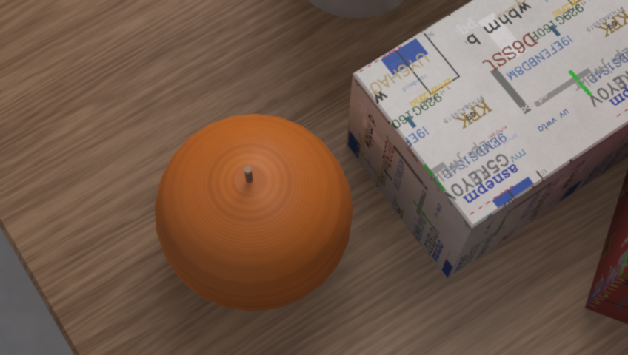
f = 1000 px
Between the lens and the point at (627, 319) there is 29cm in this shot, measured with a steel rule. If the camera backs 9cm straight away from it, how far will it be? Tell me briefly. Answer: It works out to 38cm.
